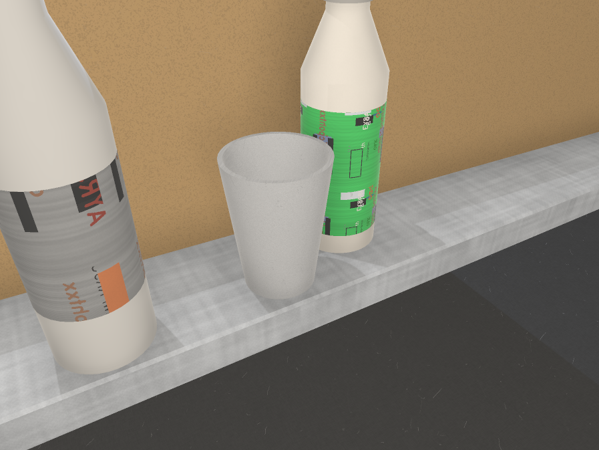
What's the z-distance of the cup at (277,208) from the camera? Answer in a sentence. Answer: Its depth is about 27.2 cm.
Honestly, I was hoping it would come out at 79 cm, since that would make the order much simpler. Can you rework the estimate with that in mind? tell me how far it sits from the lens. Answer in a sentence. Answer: Its depth is about 27.2 cm.
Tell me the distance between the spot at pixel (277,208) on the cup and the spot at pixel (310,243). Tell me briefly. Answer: ~3.9 cm
